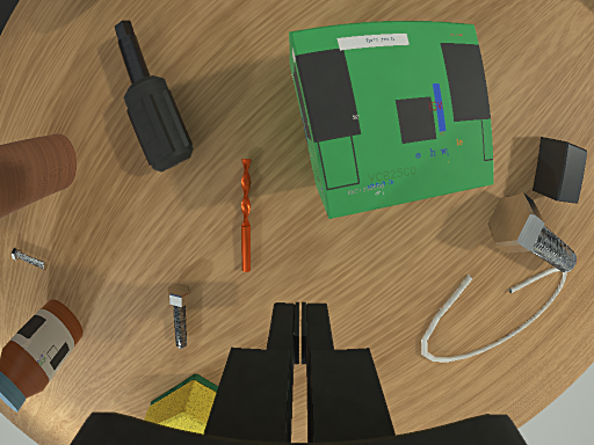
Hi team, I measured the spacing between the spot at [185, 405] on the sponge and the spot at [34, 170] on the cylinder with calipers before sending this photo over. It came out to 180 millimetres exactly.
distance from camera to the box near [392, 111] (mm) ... 75
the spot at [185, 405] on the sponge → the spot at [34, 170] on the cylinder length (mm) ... 180
